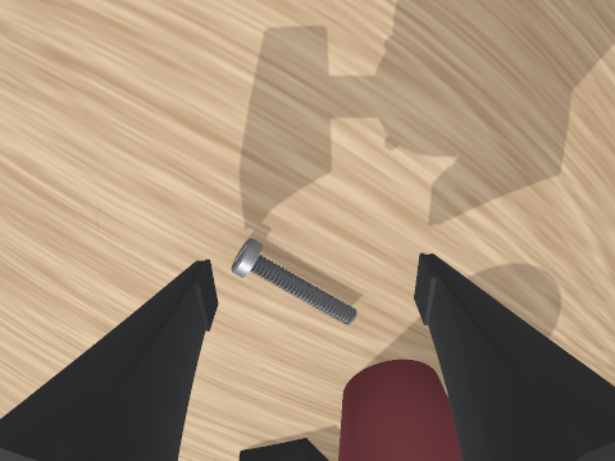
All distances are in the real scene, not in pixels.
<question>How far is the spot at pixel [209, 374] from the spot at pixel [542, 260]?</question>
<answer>They're about 17.6 centimetres apart.</answer>
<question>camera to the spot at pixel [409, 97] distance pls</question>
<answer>That's 12.2 centimetres.</answer>
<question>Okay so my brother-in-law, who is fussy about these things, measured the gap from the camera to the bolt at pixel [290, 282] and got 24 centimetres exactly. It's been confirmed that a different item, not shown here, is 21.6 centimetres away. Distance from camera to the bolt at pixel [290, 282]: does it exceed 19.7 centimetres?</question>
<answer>yes</answer>
